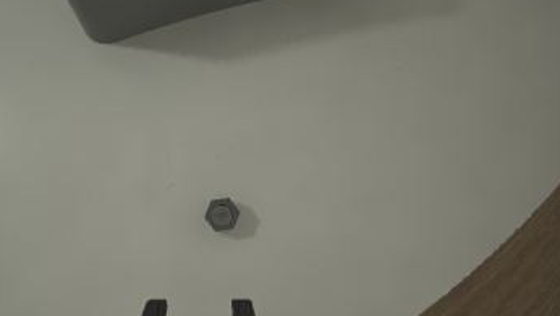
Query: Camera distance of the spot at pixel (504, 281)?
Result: 1327 millimeters
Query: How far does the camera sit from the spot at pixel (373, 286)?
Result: 242 millimeters
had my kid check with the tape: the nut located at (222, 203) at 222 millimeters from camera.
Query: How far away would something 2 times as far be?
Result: 444 millimeters
